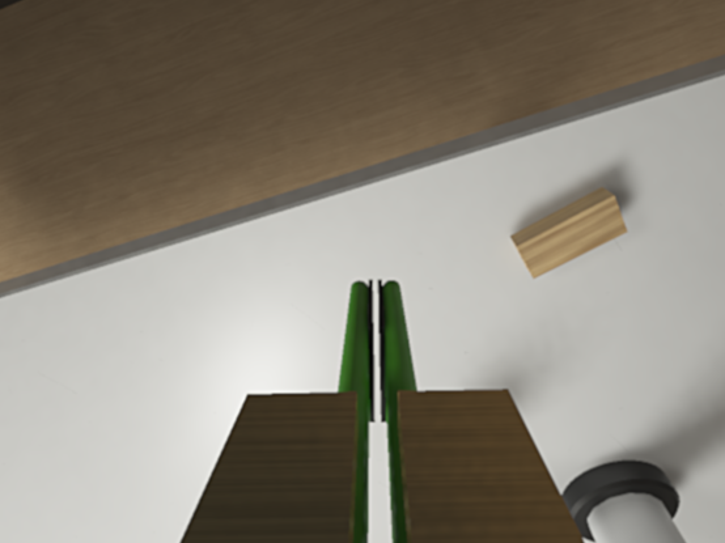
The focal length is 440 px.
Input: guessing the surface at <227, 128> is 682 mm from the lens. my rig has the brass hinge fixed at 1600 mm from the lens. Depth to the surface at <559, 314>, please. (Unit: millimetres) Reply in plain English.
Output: The surface at <559, 314> sits 280 mm from the camera.
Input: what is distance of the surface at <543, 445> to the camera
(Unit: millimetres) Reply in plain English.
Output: The surface at <543, 445> is at a depth of 342 mm.
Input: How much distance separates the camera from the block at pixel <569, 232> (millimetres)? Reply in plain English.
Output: The depth of the block at pixel <569, 232> is 236 mm.
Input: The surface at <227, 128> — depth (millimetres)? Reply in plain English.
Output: The z-distance from the camera to the surface at <227, 128> is 883 mm.
